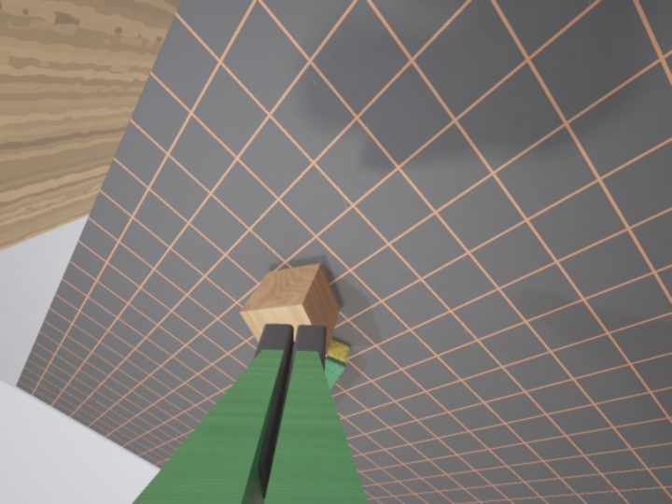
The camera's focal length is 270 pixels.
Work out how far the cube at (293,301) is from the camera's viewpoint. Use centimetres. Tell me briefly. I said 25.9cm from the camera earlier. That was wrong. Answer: Roughly 18.9 cm from the viewpoint.
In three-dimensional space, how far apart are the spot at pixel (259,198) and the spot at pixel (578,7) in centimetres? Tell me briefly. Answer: Just about 20.1 cm.
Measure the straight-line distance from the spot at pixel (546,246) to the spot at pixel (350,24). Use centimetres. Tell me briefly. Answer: Around 18.1 cm, point to point.
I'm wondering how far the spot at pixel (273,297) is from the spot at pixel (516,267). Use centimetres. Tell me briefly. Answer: About 17.8 cm.
